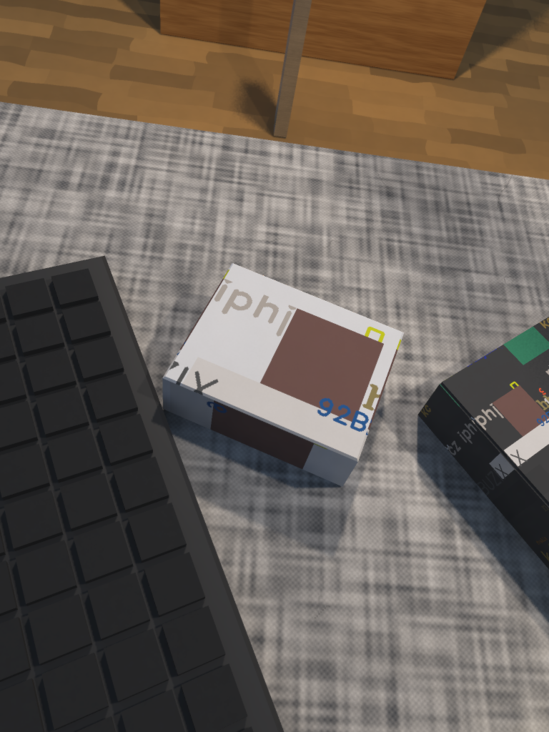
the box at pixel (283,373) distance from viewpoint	25.2 cm
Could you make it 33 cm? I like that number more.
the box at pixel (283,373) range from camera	25.2 cm
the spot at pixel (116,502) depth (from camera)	22.8 cm
